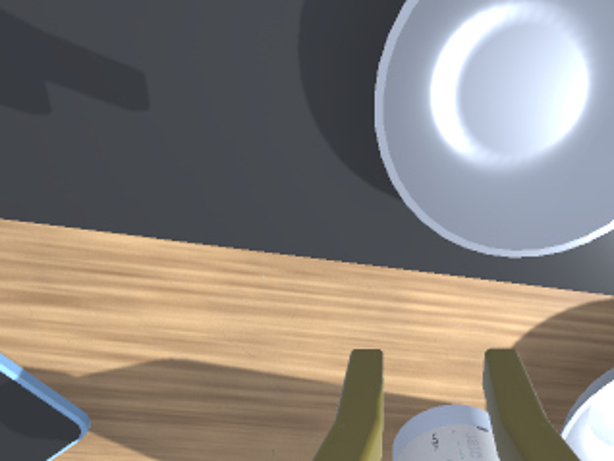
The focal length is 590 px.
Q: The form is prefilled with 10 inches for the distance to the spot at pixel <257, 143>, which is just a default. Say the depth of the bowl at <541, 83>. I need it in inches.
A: About 8.6 inches
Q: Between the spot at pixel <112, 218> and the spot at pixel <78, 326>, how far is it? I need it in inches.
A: About 2.3 inches
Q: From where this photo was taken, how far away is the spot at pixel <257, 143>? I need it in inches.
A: About 9.5 inches
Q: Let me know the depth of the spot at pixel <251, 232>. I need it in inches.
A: About 10.2 inches
